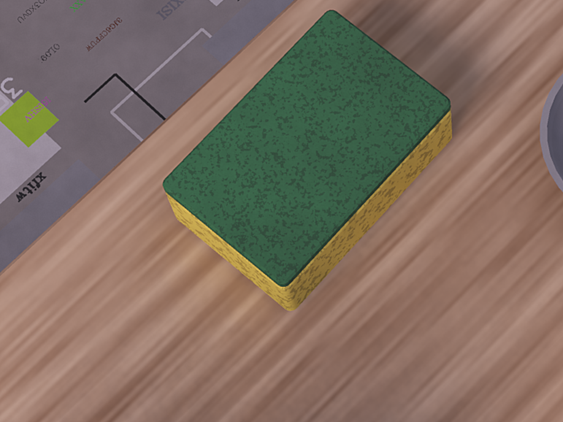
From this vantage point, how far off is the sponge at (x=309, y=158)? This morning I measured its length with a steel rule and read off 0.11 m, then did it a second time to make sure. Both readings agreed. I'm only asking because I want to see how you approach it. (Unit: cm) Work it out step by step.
Physical size = 11.0 cm (from the question)
Edge pixels: (220, 254), (399, 59)
Apparent size = √((399 − 220)² + (254 − 59)²) = 265 px
Focal length ≈ 1990 px
Distance from the camera = focal length × physical size / apparent size = 1990 × 11.0 / 265 = 82.6 cm
